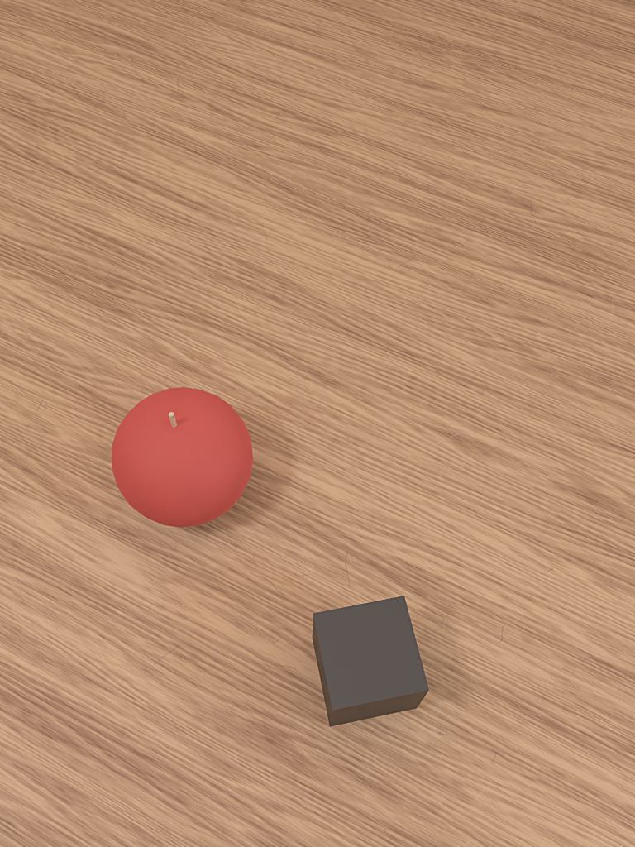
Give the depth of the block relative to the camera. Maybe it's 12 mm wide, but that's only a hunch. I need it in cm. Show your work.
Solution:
Physical size ≈ 4.7 cm
Opposite edges: (318, 670), (419, 650)
Apparent size = sqrt((419 - 318)^2 + (670 - 650)^2) = 103 px
Focal length ≈ 790 px
Depth = focal length * physical size / apparent size = 790 * 4.7 / 103 = 36.0 cm
